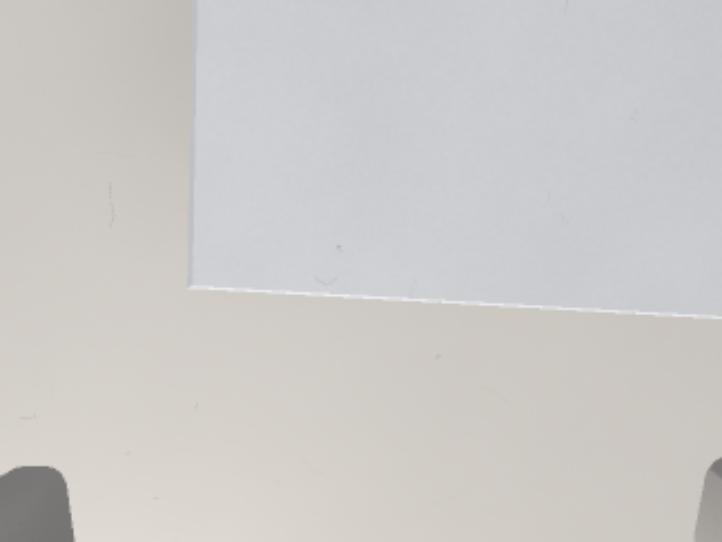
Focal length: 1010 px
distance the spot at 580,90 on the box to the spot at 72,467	16cm
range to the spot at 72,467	24cm
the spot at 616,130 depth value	15cm
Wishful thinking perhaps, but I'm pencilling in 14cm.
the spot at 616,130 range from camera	15cm
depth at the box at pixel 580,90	14cm
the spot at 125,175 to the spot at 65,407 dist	6cm
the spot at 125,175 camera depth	21cm
